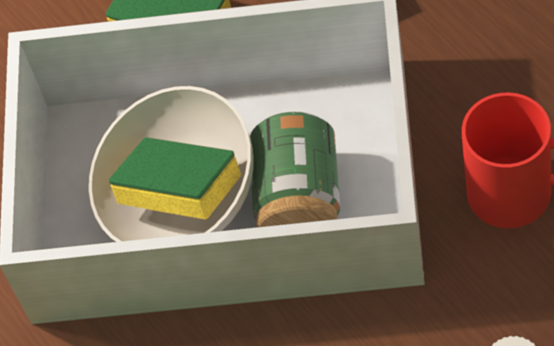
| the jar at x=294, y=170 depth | 174 cm |
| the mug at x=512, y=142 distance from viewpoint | 179 cm |
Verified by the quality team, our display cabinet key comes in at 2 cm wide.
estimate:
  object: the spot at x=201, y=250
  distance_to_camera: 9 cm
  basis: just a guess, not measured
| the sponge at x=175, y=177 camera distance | 176 cm |
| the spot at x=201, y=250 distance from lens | 168 cm |
